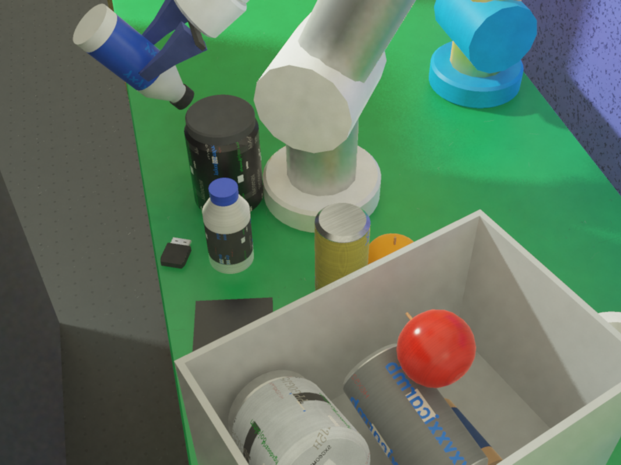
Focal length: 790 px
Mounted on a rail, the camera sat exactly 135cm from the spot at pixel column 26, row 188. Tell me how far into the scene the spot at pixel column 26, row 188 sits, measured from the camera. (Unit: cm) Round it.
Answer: 135cm
